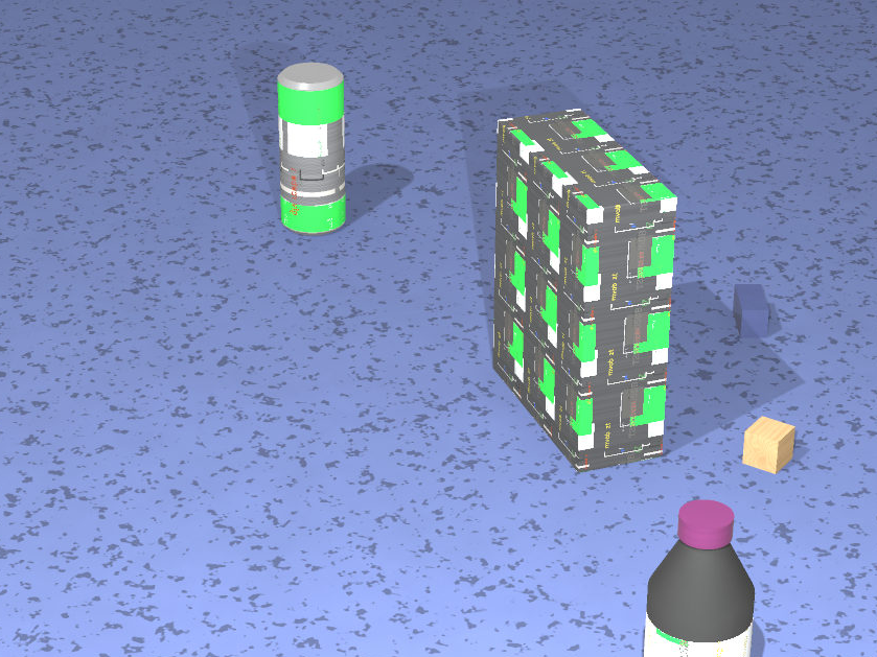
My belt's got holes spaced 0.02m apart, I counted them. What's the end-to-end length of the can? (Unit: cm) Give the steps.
Depth ≈ 194.9 cm
Edge pixels: (310, 63), (313, 235)
Size in the image = sqrt((313 - 310)^2 + (235 - 63)^2) = 172 px
Focal length ≈ 2410 px
Real size = depth * size in the image / focal length = 194.9 * 172 / 2410 = 13.9 cm
